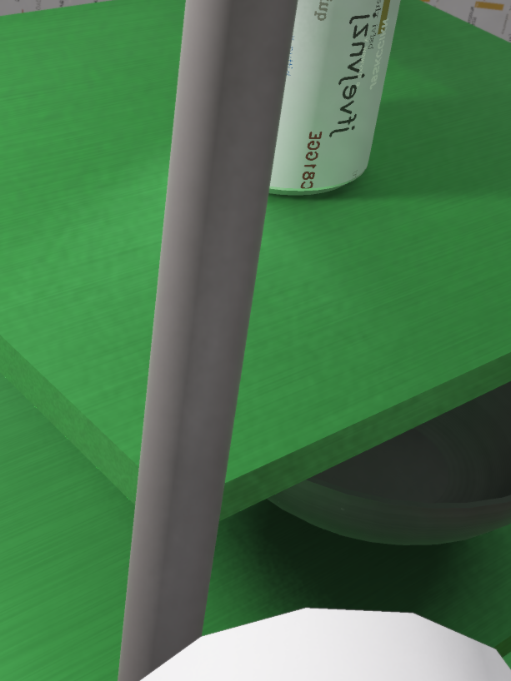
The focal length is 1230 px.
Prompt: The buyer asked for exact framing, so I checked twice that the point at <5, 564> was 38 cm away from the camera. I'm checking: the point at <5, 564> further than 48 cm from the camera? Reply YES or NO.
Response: NO

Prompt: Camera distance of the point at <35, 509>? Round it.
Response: Roughly 40 cm

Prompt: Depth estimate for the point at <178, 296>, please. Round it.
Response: Roughly 19 cm

